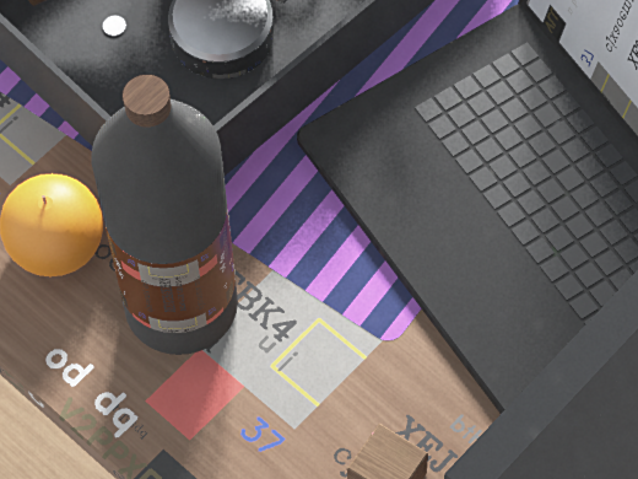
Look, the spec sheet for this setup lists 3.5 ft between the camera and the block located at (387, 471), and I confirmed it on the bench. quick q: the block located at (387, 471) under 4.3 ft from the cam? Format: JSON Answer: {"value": true}
